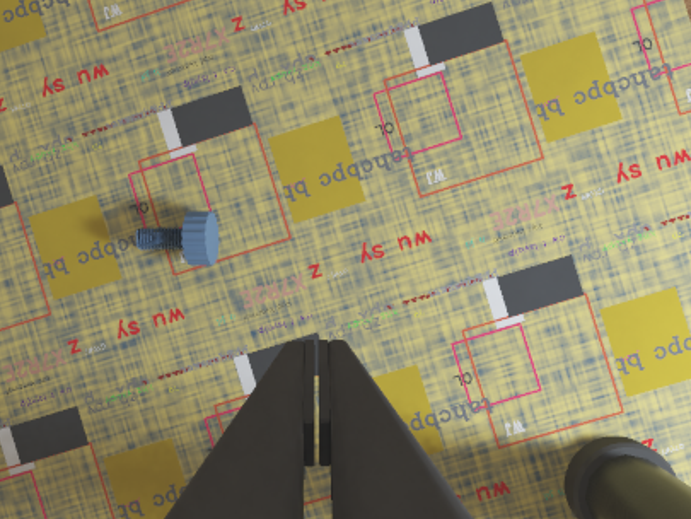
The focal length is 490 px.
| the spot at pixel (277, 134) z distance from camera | 451 millimetres |
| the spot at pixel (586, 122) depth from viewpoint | 456 millimetres |
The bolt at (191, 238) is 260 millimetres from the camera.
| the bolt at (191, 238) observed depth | 260 millimetres |
